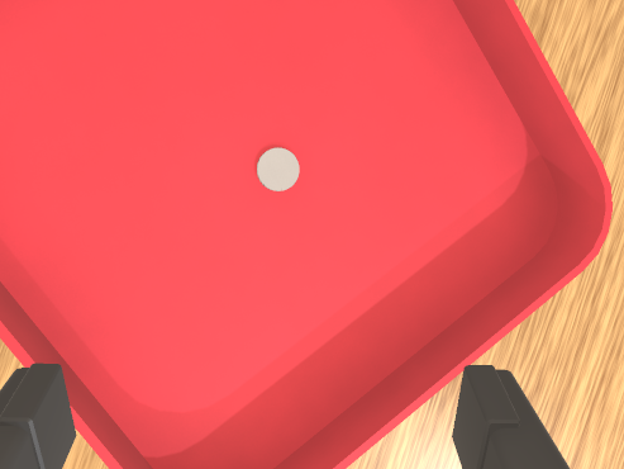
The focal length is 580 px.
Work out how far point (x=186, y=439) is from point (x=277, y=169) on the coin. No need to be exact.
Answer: Approximately 5 in
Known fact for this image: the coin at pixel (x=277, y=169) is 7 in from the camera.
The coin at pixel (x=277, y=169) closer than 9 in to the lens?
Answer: Yes
